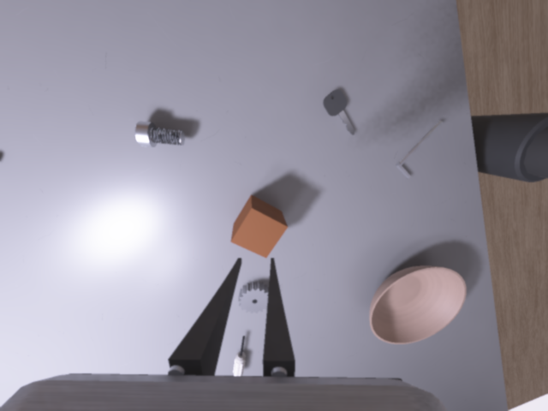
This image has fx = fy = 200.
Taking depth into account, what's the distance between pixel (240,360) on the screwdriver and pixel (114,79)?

42.8 cm

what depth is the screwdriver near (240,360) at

34.9 cm

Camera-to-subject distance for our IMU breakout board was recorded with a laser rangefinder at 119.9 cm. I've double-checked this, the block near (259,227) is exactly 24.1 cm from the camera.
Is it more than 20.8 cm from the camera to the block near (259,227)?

Yes

